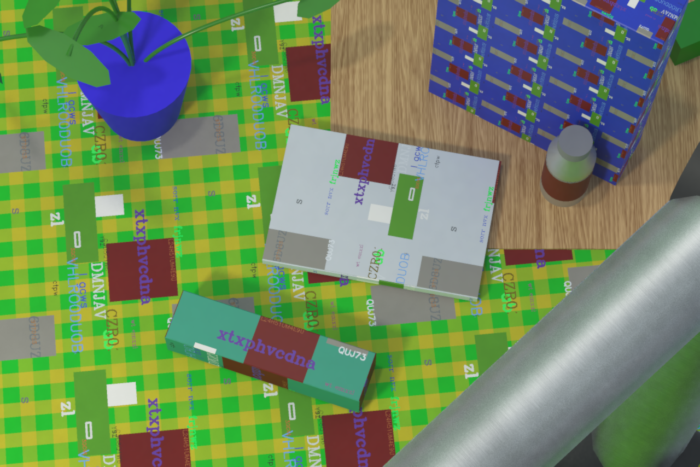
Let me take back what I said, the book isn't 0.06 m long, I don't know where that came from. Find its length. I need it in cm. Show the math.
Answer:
Depth ≈ 198.1 cm
Opposite edges: (276, 194), (489, 231)
Size in the image = √((489 − 276)² + (231 − 194)²) = 216 px
Focal length ≈ 2160 px
Physical size = depth × size in the image / focal length = 198.1 × 216 / 2160 = 19.8 cm
